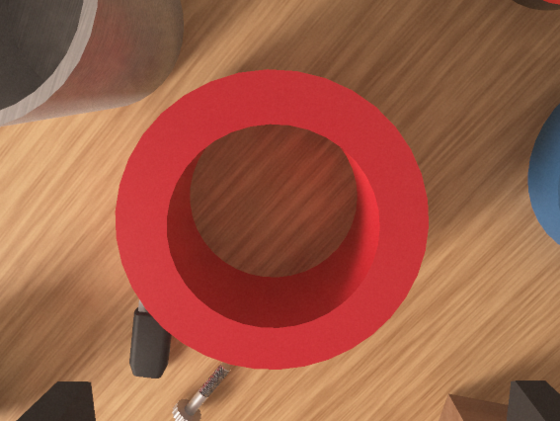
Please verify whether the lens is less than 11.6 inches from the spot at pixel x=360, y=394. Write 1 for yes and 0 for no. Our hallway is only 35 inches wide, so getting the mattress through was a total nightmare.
1
